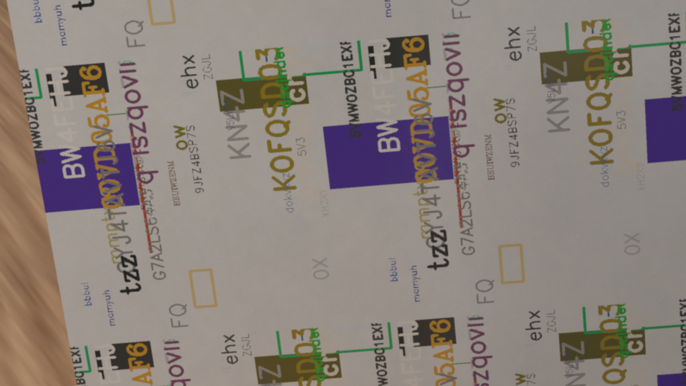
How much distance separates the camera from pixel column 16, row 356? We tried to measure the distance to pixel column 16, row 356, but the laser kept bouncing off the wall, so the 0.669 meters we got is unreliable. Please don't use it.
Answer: 0.929 meters
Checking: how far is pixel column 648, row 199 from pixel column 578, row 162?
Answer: 0.024 meters
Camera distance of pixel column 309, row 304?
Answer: 0.662 meters
